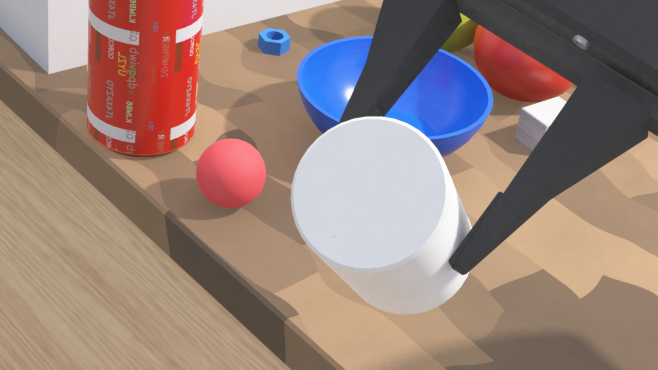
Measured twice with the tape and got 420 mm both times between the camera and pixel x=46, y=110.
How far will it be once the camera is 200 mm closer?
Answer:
220 mm
